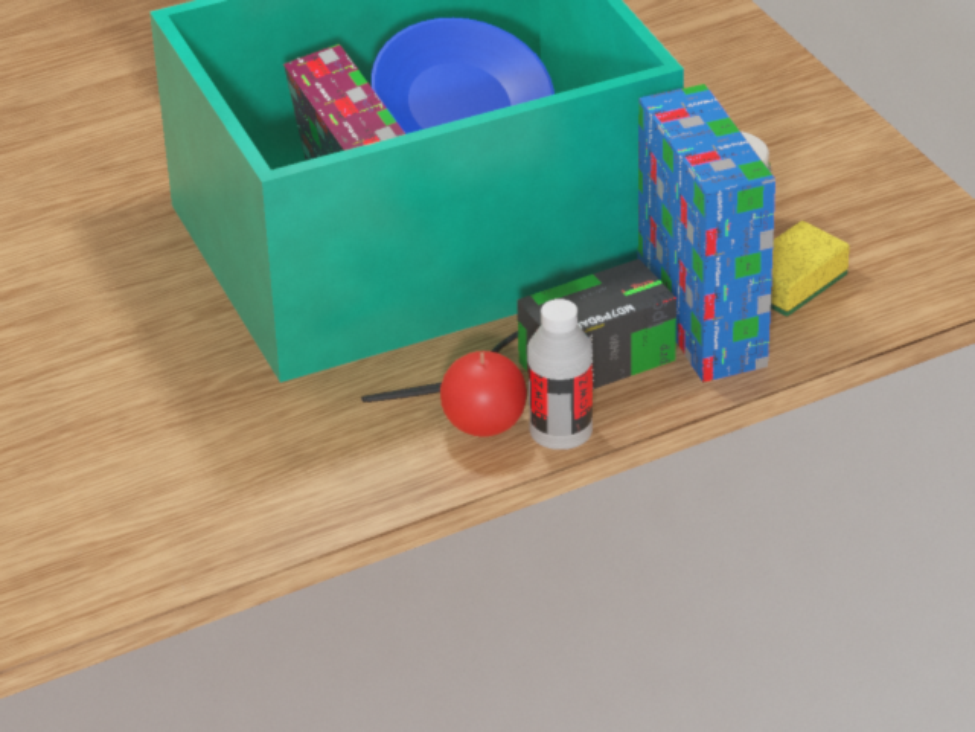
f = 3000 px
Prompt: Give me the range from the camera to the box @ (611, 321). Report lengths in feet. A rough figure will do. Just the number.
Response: 9

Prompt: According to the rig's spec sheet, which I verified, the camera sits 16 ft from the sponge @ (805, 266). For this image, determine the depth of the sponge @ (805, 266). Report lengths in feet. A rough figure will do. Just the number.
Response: 16

